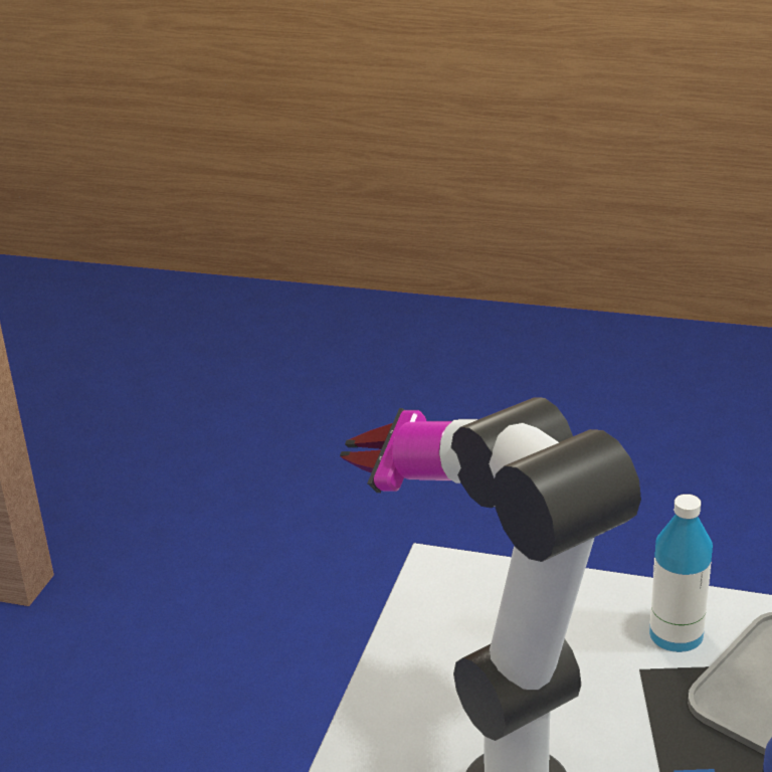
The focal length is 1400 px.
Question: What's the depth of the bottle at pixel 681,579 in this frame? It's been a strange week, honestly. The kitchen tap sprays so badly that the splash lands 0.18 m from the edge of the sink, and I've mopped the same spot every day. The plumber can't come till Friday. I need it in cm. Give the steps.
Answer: True size ≈ 6.5 cm
Edge pixels: (653, 571), (708, 575)
Size in the image = √((708 - 653)² + (575 - 571)²) = 55 px
Depth = focal length · true size / size in the image = 1400 · 6.5 / 55 = 165.5 cm
